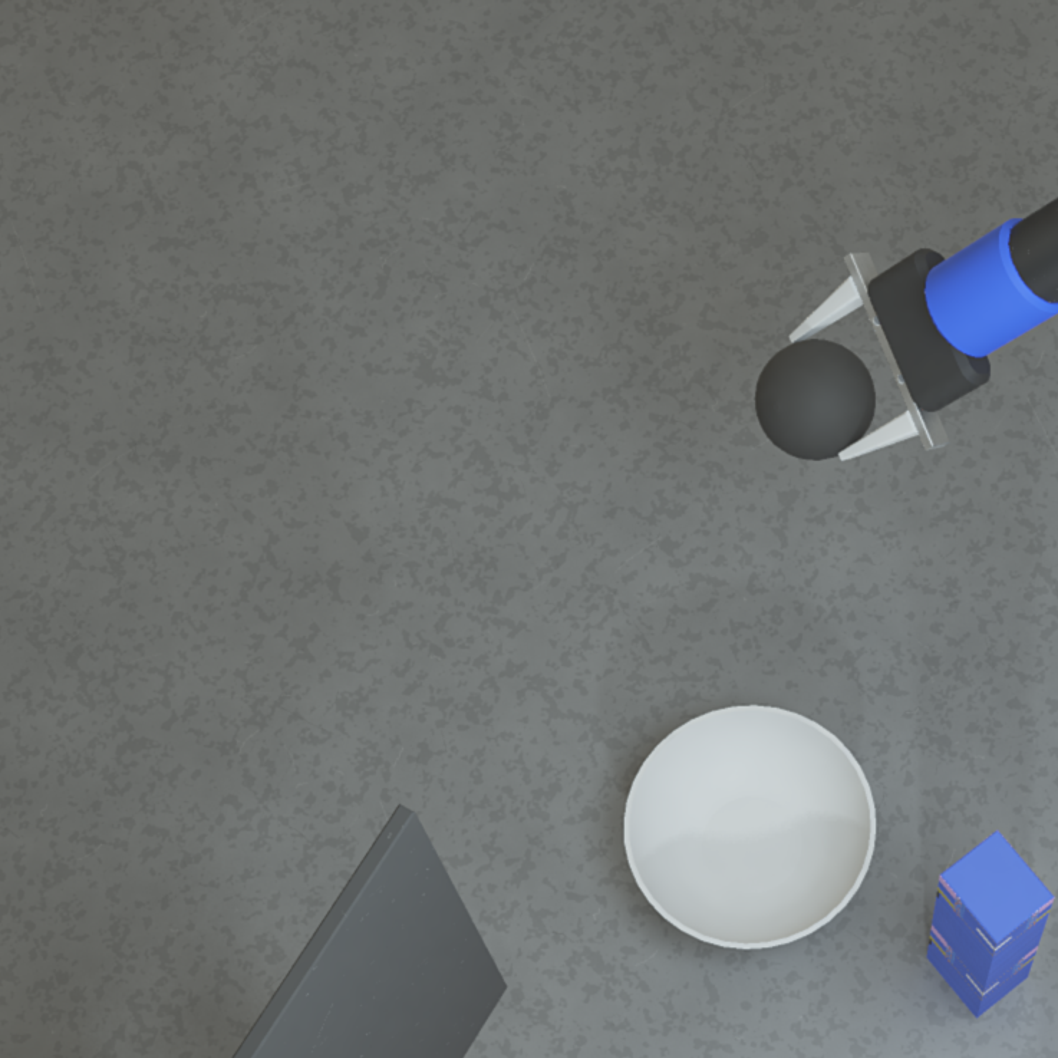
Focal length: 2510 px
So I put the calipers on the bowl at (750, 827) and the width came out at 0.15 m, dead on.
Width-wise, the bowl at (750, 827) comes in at 0.15 m.
